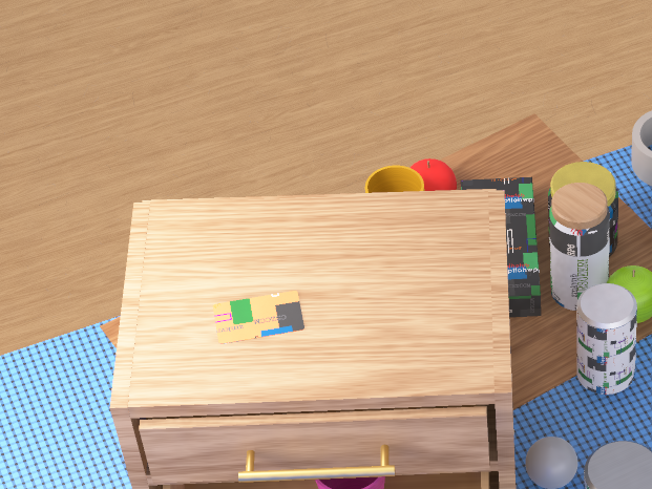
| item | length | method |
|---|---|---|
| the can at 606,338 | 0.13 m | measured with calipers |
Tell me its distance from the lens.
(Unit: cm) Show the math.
Physical span = 13.0 cm (your figure)
Edge pixels: (606, 283), (606, 394)
Apparent span = 394 - 283 = 111 px
Focal length ≈ 2110 px
Distance = focal length × physical span / apparent span = 2110 × 13.0 / 111 = 247.1 cm
